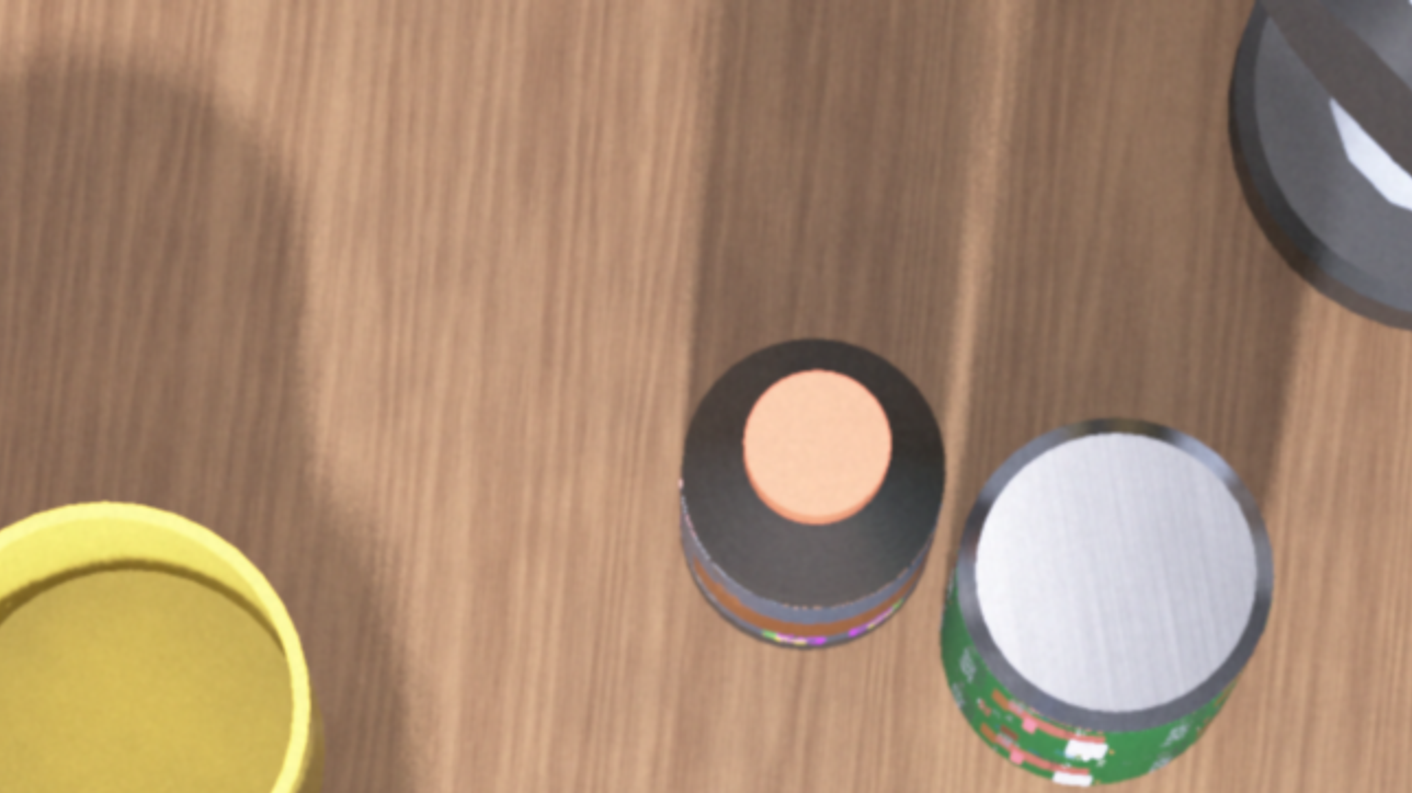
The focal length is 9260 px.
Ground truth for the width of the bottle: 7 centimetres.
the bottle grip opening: 7 centimetres
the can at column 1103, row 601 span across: 8 centimetres
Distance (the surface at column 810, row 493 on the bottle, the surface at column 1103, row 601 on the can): 8 centimetres
